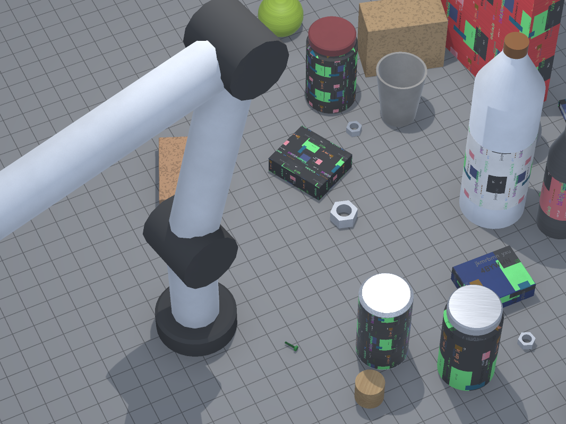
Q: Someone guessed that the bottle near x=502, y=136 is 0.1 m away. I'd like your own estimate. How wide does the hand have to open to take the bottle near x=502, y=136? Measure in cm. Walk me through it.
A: Distance from the camera ≈ 206.2 cm
Edges: (469, 125), (537, 134)
Size in pixels = sqrt((537 - 469)^2 + (134 - 125)^2) = 69 px
Focal length ≈ 1640 px
True size = distance from the camera * size in pixels / focal length = 206.2 * 69 / 1640 = 8.7 cm
